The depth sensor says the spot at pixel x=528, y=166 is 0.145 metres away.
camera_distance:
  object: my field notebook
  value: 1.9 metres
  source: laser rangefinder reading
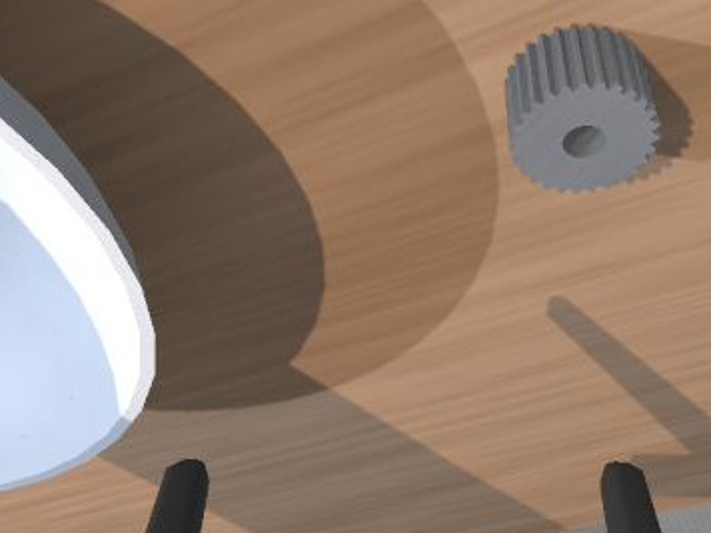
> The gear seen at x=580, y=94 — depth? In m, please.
0.133 metres
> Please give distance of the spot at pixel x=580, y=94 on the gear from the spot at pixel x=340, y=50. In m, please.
0.04 metres
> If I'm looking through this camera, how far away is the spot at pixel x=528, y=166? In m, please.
0.145 metres
